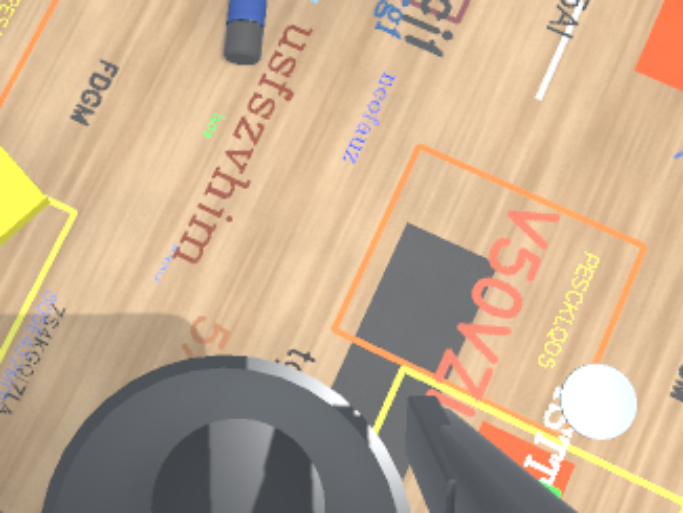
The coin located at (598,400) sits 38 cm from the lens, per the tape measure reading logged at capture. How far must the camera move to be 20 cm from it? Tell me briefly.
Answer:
Going by the figure you gave, it's 18 cm.
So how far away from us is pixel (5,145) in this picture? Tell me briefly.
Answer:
38.1 cm.
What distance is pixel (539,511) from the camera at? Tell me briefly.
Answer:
It's 13.6 cm away.
